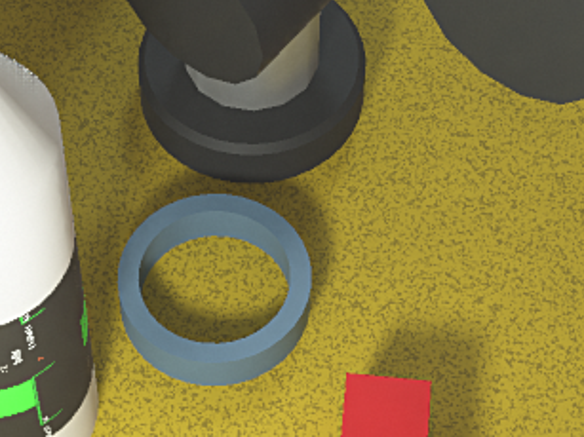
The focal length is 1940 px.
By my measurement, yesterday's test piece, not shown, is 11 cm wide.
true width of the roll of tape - 9.5 cm
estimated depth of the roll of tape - 99.9 cm
